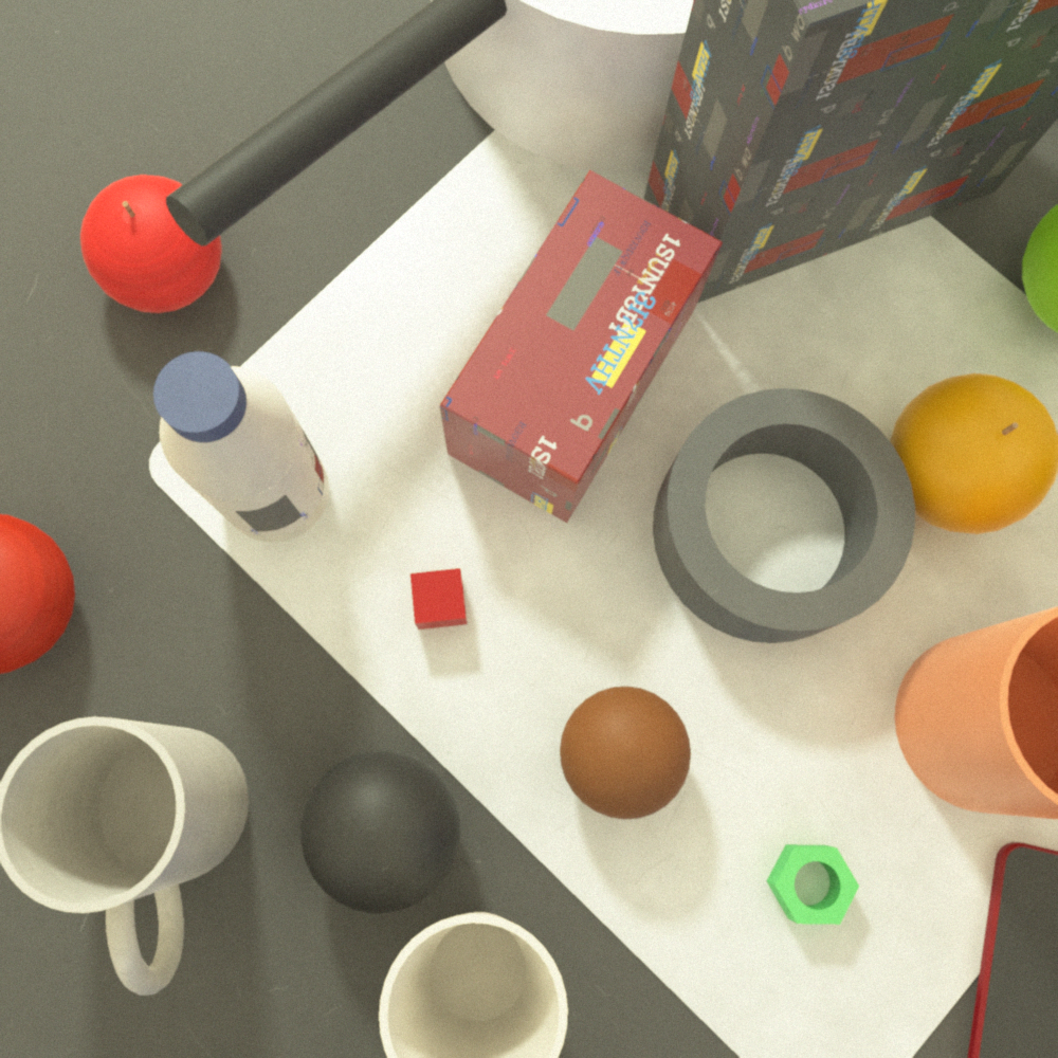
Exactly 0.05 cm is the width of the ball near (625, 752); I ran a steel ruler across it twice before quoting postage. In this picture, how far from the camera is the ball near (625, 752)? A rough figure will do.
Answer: ~0.46 metres
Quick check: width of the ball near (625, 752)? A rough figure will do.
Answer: About 0.05 metres, going by the photo. Is 0.05 cm a typo?
